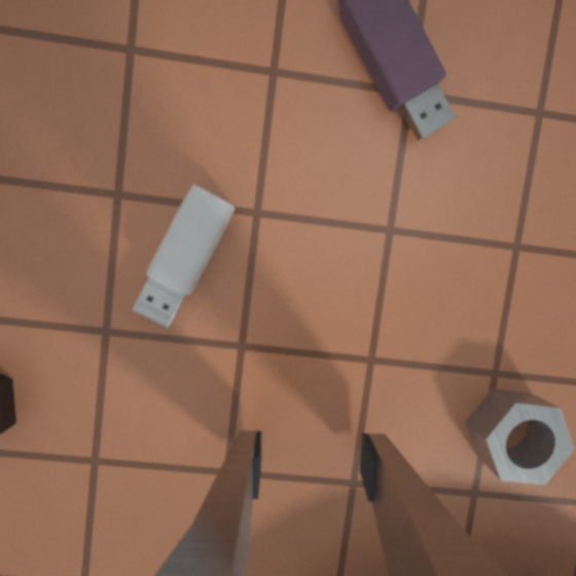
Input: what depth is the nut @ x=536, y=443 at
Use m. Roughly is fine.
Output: 0.14
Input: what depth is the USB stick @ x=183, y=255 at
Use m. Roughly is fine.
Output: 0.12
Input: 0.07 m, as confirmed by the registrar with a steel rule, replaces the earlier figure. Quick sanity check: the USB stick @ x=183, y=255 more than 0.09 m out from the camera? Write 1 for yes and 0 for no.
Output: 0
